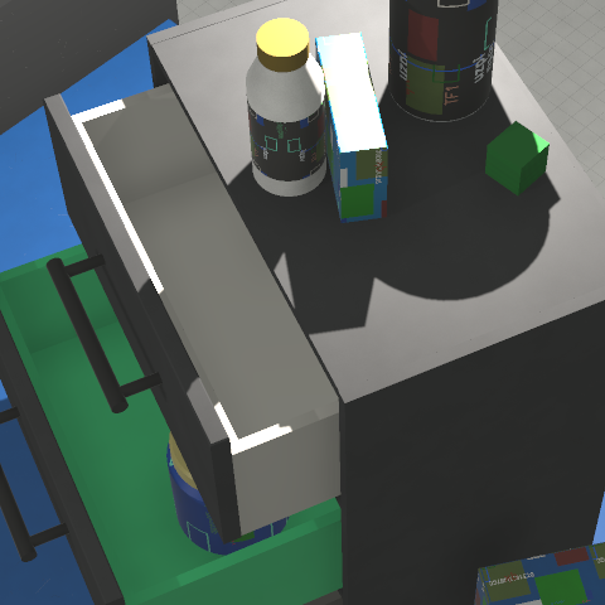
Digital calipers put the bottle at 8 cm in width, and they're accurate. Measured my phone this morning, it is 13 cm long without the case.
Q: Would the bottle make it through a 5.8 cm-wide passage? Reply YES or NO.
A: NO
